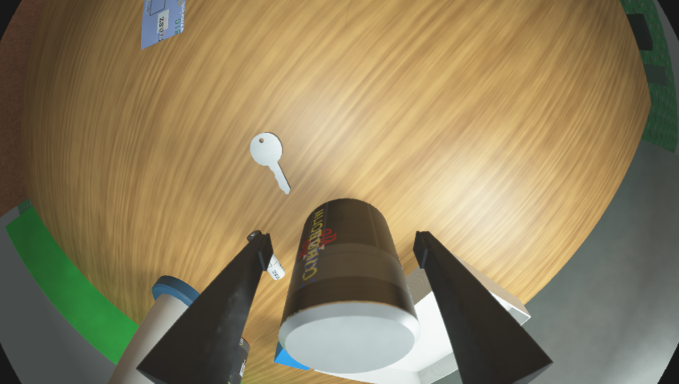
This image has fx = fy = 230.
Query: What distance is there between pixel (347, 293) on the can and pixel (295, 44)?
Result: 0.158m
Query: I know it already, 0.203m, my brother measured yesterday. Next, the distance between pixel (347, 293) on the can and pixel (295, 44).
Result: 0.203m
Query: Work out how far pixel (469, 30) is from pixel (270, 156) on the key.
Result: 0.239m
